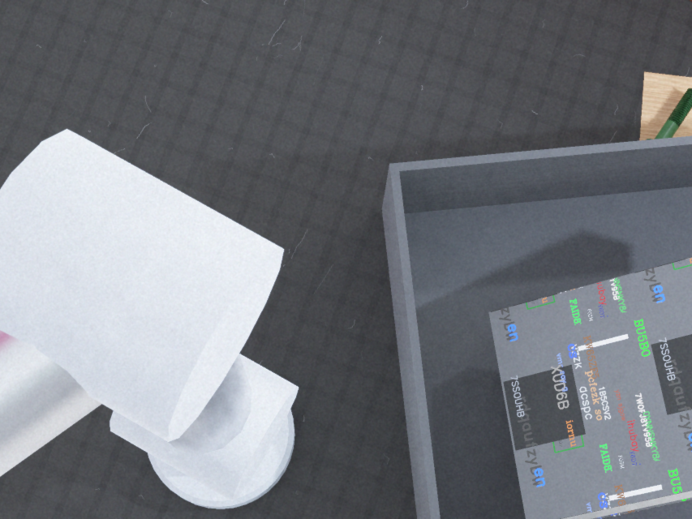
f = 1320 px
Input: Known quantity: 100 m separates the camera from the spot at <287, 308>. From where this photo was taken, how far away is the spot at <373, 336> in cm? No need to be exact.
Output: 105 centimetres
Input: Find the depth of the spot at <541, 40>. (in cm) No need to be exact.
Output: 111 centimetres
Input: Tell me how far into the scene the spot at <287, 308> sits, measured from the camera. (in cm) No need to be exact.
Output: It looks closer to 105 centimetres, so I'd double-check that 100 m.
